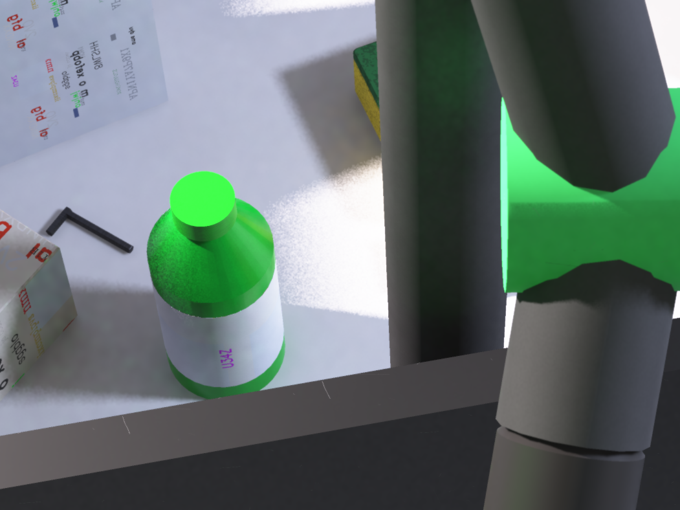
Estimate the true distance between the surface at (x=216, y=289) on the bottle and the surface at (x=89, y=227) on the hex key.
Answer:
160 mm
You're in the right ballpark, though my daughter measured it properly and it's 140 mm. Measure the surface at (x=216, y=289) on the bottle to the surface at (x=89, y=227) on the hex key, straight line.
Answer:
140 mm
